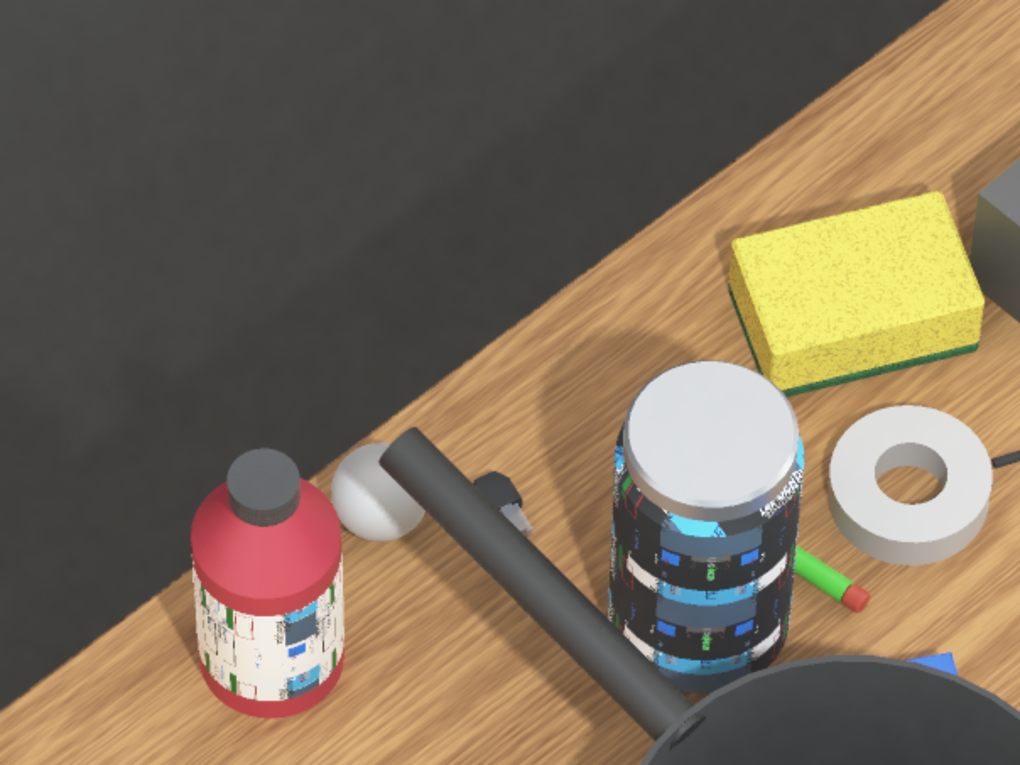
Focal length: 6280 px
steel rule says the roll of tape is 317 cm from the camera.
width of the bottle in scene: 7 cm
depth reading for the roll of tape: 317 cm
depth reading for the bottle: 301 cm
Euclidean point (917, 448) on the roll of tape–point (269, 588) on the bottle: 37 cm
